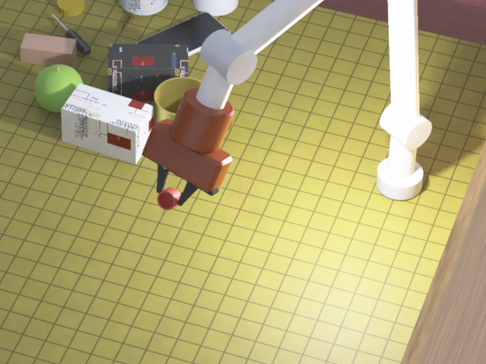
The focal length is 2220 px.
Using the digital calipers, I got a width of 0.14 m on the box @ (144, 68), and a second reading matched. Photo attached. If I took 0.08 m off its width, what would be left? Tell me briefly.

It works out to 0.06 m.

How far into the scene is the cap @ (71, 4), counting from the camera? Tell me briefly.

4.16 m from the camera.

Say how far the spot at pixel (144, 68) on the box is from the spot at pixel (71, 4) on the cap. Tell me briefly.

It comes to 0.3 m.

